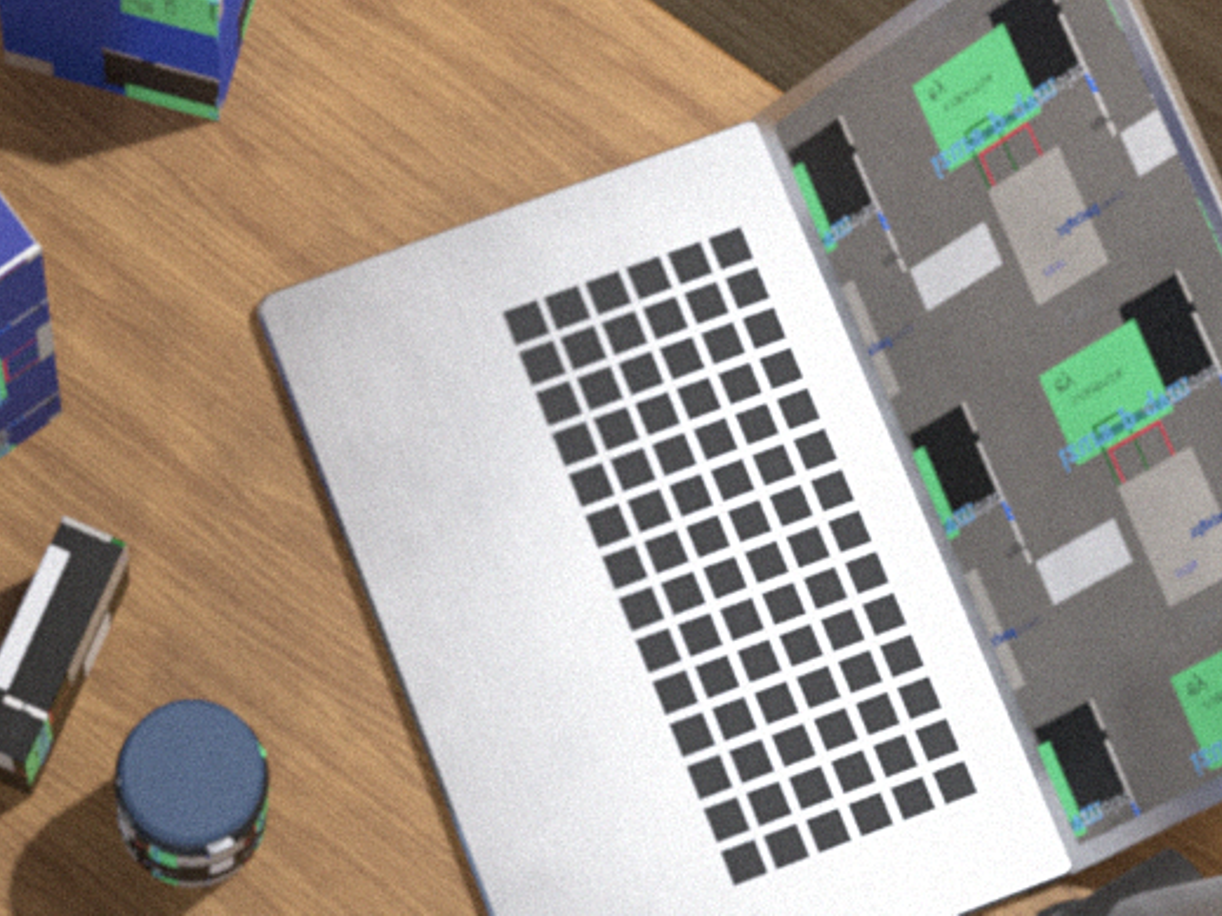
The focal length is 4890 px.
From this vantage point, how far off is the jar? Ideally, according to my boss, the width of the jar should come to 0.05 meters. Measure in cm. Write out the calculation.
Real size ≈ 6.0 cm
Edge pixels: (116, 793), (267, 793)
Size in the image = 267 − 116 = 151 px
Distance = focal length × real size ÷ size in the image = 4890 × 6.0 ÷ 151 = 194.3 cm
